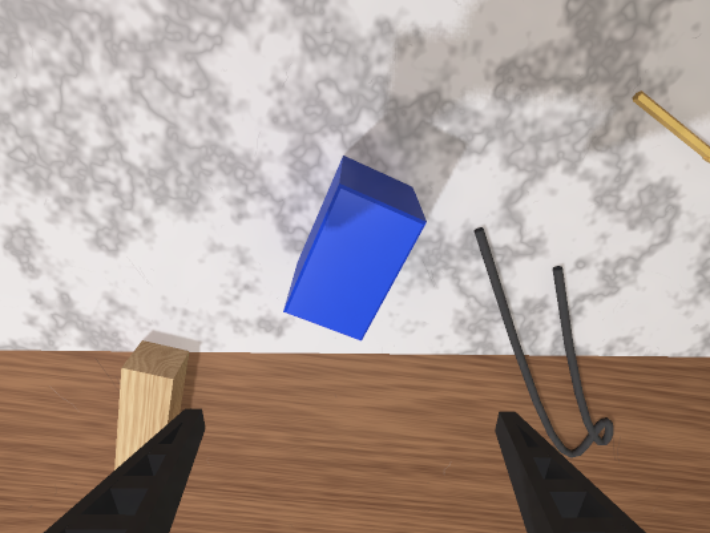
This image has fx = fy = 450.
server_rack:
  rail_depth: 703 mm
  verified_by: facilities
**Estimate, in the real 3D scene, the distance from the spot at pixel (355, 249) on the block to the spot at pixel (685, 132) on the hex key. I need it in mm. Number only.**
179

